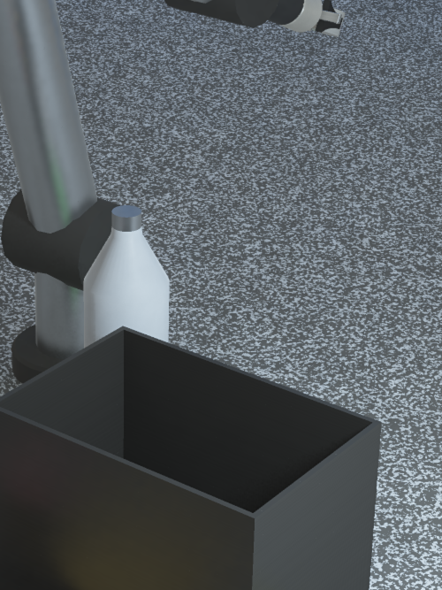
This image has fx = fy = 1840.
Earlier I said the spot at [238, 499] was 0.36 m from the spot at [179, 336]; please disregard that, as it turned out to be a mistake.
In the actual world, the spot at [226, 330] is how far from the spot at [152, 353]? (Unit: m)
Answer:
Around 0.5 m, point to point.
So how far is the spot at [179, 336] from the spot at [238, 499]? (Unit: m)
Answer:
Roughly 0.5 m.
